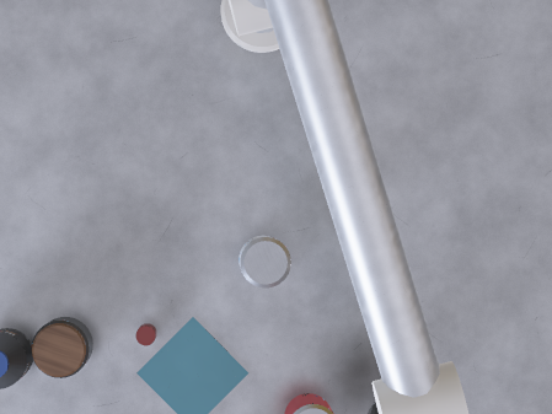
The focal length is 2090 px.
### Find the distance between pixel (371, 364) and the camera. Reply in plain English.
Depth: 2.31 m.

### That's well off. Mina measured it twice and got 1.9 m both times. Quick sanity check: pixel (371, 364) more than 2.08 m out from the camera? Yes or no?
No.

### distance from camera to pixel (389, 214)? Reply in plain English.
1.52 m from the camera.

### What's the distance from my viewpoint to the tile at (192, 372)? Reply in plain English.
Depth: 1.89 m.

